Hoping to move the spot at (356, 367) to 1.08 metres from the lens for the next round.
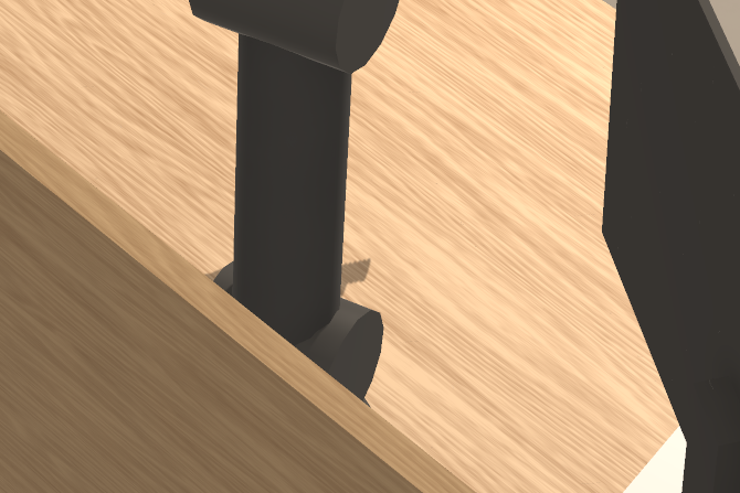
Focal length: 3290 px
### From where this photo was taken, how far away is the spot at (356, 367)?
2.38 metres

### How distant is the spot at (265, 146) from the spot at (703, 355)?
0.33 metres

